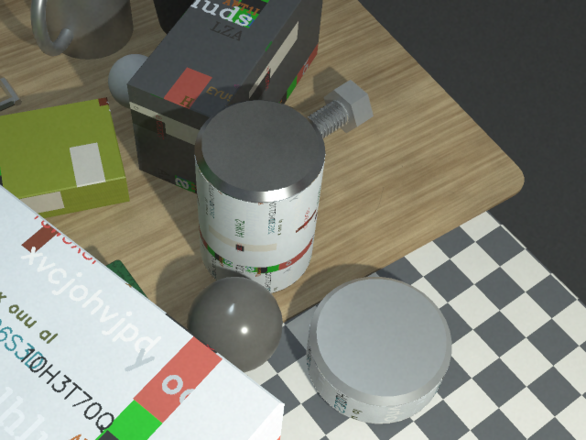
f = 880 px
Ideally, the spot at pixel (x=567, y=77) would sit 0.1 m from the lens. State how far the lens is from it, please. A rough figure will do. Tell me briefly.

Around 1.9 m.

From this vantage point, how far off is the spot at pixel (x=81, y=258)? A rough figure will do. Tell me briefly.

The camera is 0.23 m from the spot at pixel (x=81, y=258).

